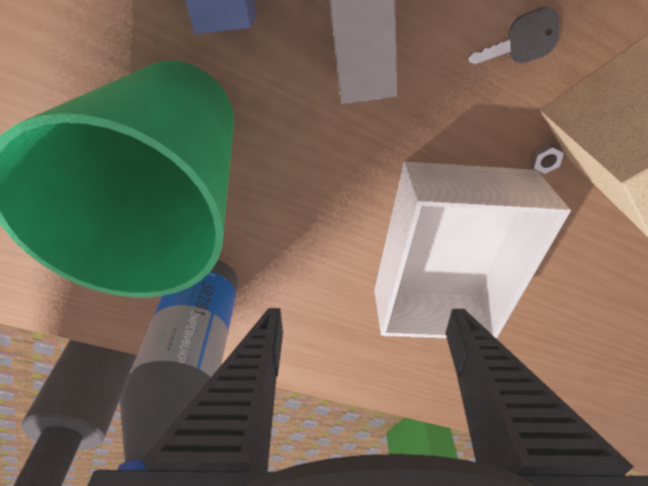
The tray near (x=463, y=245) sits 30 centimeters from the camera.
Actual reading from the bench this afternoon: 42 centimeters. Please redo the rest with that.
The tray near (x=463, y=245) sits 42 centimeters from the camera.
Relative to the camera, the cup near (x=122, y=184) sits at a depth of 30 centimeters.
